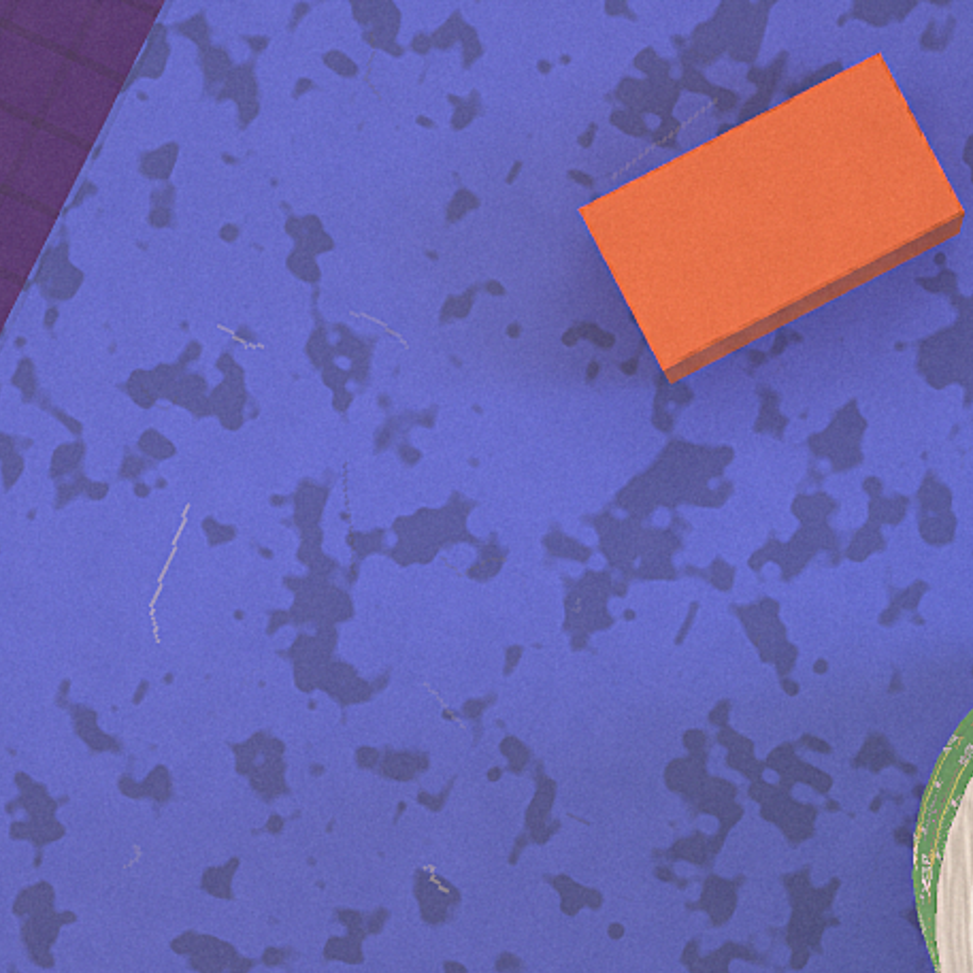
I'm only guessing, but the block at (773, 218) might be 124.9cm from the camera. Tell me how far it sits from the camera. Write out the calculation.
True size ≈ 5.2 cm
Endpoints: (624, 296), (924, 140)
Apparent size = √((924 - 624)² + (296 - 140)²) = 338 px
Focal length ≈ 2950 px
Depth = focal length × true size / apparent size = 2950 × 5.2 / 338 = 45.4 cm
